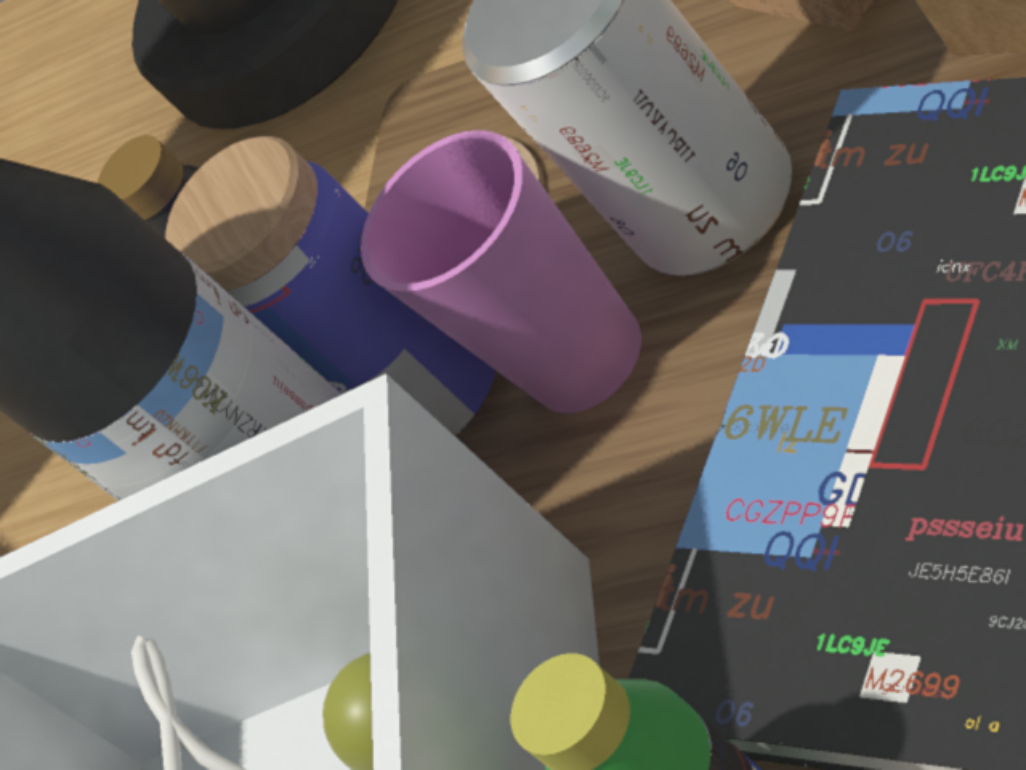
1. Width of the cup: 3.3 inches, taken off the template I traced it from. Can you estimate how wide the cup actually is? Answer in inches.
3.3 inches
